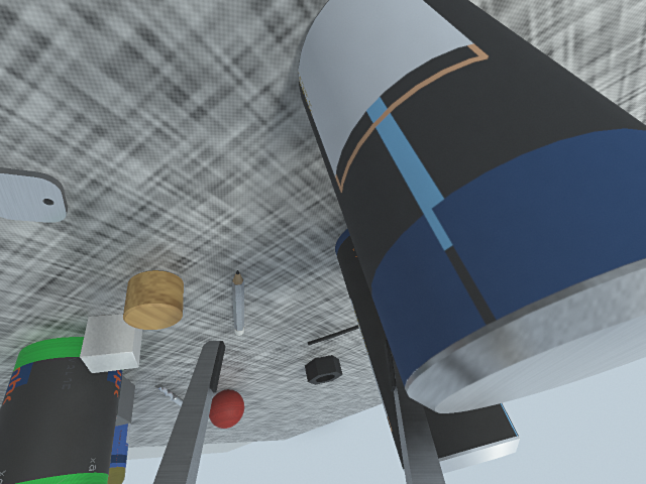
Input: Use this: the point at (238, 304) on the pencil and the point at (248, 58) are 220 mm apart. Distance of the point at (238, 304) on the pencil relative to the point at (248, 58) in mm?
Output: 220 mm.
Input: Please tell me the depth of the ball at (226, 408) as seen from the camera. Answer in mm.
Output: About 503 mm.
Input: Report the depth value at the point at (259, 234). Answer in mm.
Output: About 259 mm.
